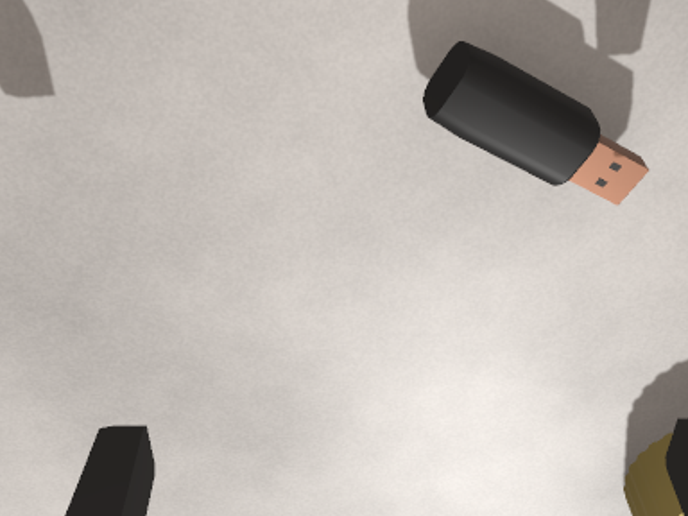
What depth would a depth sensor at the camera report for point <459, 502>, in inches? 8 inches
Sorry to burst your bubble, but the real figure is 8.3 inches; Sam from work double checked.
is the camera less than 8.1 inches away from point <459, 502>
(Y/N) N
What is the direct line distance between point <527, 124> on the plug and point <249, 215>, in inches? 2.1 inches
